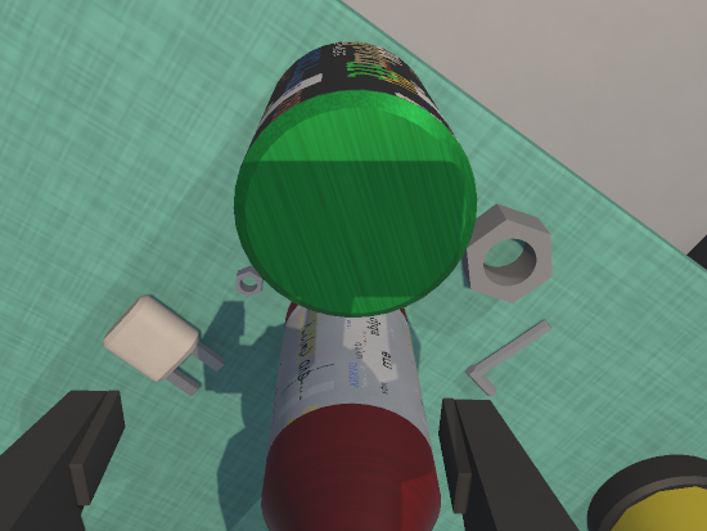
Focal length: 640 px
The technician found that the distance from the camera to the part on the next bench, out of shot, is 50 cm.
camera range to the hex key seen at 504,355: 34.1 cm
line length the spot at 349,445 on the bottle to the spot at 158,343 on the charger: 14.3 cm
